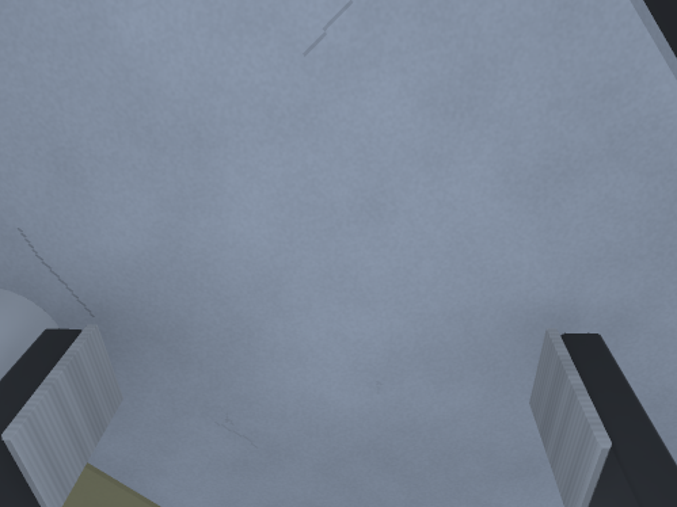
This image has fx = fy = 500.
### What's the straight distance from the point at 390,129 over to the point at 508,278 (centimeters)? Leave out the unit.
3.6

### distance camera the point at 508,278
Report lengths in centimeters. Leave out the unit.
9.3

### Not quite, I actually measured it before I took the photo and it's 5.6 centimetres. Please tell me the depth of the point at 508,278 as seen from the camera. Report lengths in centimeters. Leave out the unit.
5.6

